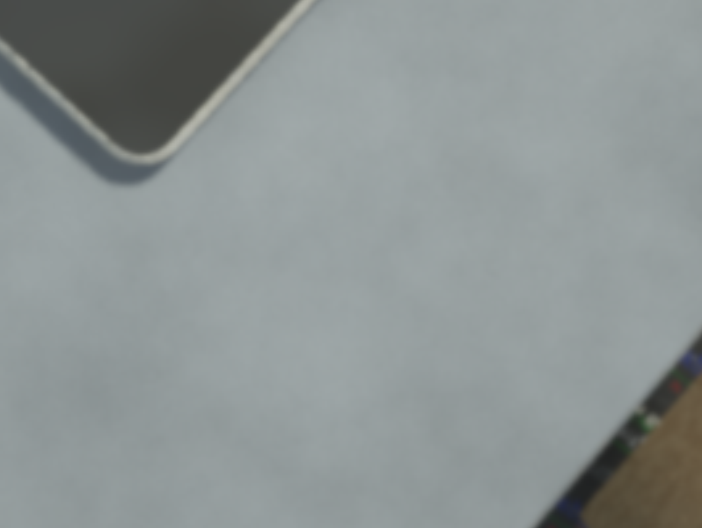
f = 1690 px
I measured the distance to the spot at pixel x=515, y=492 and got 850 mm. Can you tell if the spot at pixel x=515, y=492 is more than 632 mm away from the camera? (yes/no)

Yes

